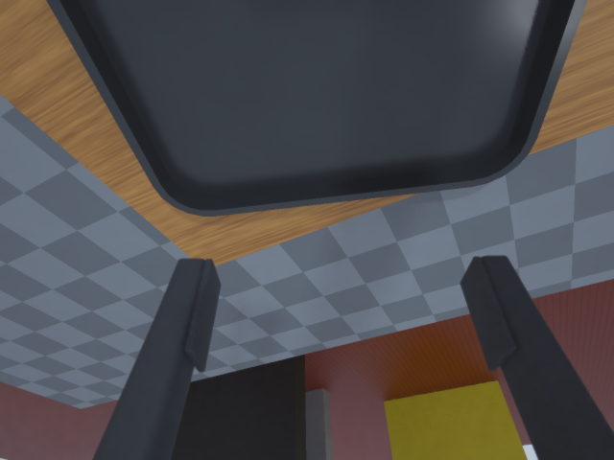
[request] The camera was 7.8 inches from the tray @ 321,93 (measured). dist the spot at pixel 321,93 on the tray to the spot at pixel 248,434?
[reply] Approx. 51.1 inches.
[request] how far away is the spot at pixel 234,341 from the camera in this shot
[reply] Approx. 16.1 inches.
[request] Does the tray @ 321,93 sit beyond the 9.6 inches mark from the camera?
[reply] No.
